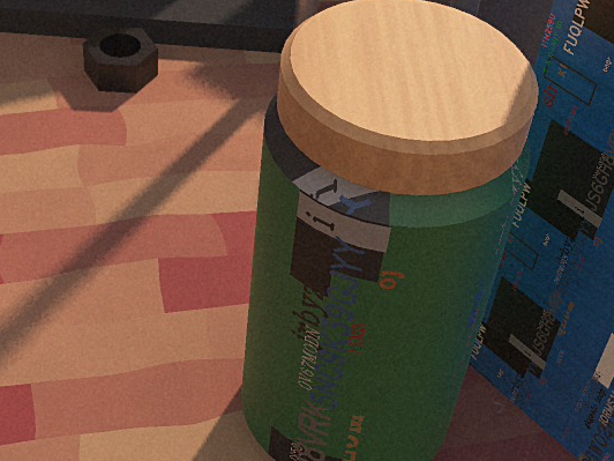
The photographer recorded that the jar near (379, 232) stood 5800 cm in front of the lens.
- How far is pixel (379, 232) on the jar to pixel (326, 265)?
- Roughly 1.8 cm.
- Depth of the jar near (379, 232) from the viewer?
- It looks closer to 23 cm, so I'd double-check that 5800 cm.
